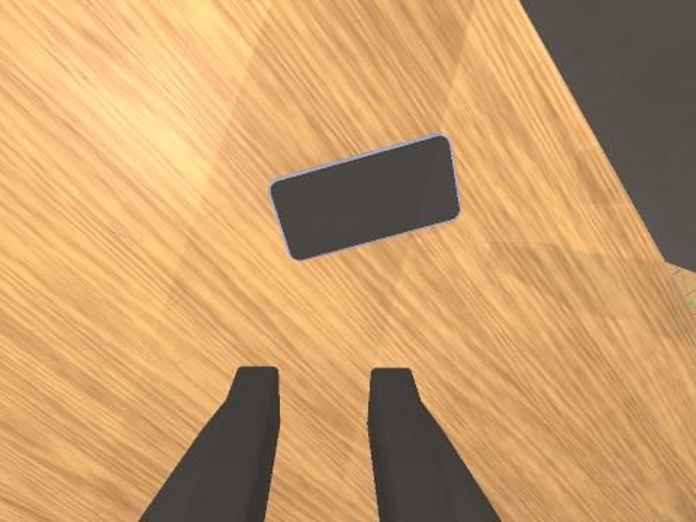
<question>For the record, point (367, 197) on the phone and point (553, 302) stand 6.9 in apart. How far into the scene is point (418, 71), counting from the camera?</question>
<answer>9.3 in</answer>
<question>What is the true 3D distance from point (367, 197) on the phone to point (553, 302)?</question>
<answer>6.9 in</answer>
